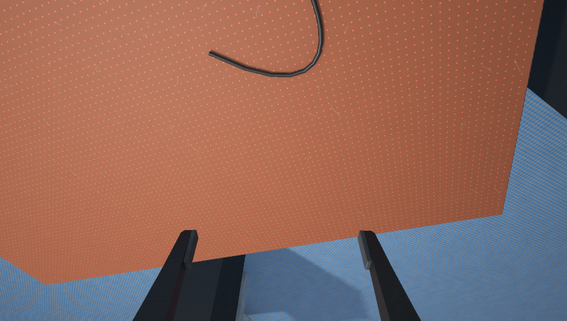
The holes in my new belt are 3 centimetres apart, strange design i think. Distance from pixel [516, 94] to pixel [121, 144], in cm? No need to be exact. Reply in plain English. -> The straight-line distance between pixel [121, 144] and pixel [516, 94] is 55 centimetres.
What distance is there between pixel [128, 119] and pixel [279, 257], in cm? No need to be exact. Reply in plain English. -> From pixel [128, 119] to pixel [279, 257] it is 185 centimetres.
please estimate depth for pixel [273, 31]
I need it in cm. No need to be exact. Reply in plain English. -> The depth of pixel [273, 31] is 35 centimetres.
